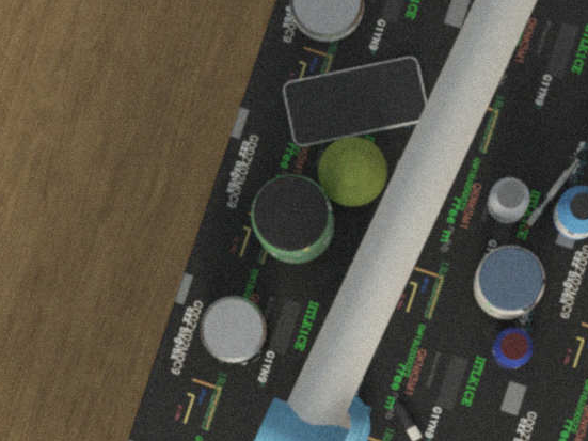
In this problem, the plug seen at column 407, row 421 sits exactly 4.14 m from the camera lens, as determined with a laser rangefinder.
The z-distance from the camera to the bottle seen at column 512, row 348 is 4.04 m.
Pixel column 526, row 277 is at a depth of 4.02 m.
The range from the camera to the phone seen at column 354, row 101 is 4.19 m.
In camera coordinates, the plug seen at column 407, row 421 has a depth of 4.14 m.
